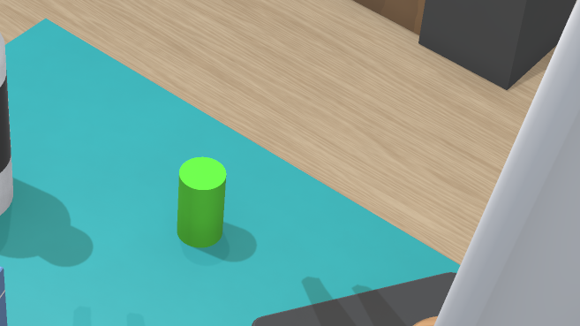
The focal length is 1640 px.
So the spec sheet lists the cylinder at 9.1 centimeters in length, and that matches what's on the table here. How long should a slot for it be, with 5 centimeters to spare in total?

14.1 centimeters.

